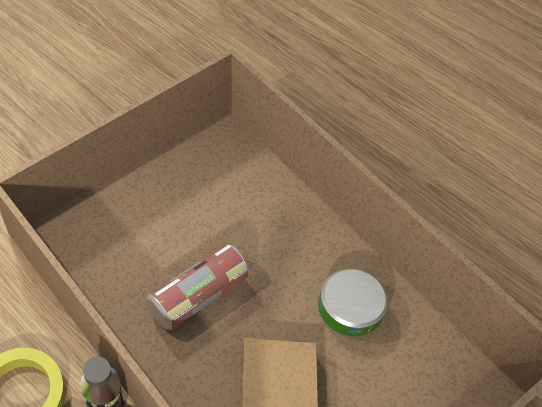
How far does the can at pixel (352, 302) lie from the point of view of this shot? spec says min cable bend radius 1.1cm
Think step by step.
Actual size ~ 8.4 cm
Opposite edges: (322, 287), (383, 317)
Size in pixels = sqrt((383 - 322)**2 + (317 - 287)**2) = 68 px
Focal length ~ 740 px
Distance = focal length * actual size / size in pixels = 740 * 8.4 / 68 = 91.4 cm
